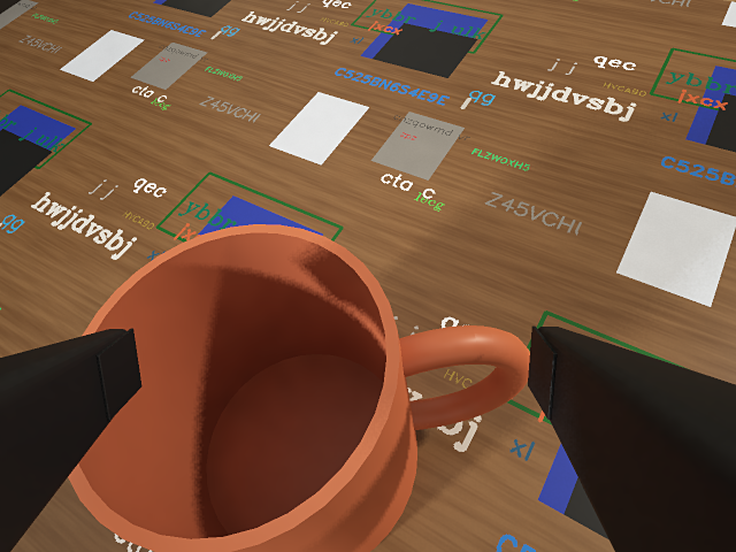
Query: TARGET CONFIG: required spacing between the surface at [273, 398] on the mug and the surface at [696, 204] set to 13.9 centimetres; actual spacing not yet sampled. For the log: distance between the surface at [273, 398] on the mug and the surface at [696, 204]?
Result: 20.4 centimetres
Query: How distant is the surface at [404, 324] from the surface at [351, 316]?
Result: 5.5 centimetres
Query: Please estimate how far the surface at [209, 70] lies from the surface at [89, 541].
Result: 27.5 centimetres
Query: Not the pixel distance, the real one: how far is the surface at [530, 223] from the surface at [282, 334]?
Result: 12.5 centimetres
